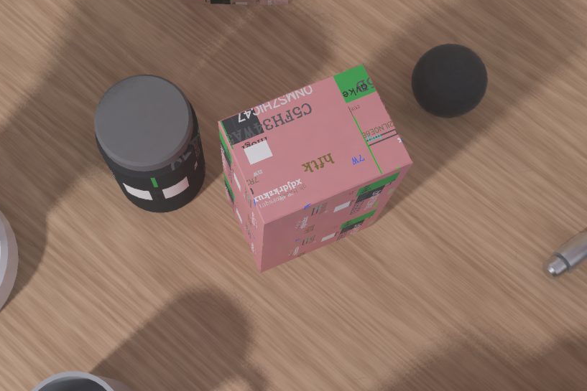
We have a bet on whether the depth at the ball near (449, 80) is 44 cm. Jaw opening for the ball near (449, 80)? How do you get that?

Distance from the camera ≈ 60.5 cm
Endpoints: (411, 81), (487, 81)
Apparent size = 487 - 411 = 76 px
Focal length ≈ 810 px
Real size = distance from the camera × apparent size / focal length = 60.5 × 76 / 810 = 5.7 cm
